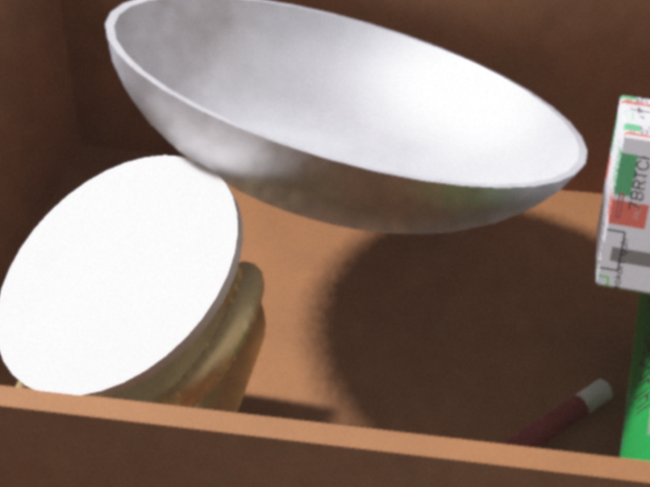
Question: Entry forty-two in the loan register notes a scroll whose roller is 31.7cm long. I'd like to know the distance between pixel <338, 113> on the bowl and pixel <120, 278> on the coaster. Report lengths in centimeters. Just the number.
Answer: 15.6

